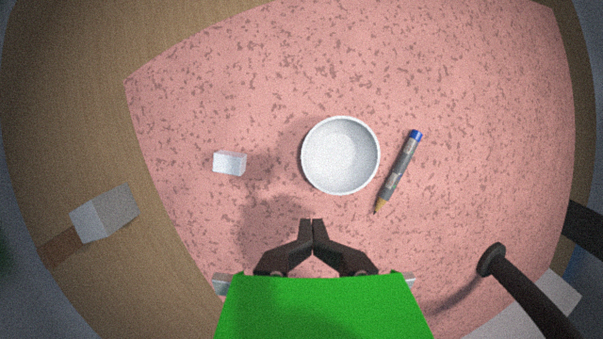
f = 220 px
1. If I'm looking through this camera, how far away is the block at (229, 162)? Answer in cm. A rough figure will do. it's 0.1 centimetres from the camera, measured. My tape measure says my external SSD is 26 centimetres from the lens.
It looks closer to 25 centimetres, so I'd double-check that 0.1 centimetres.
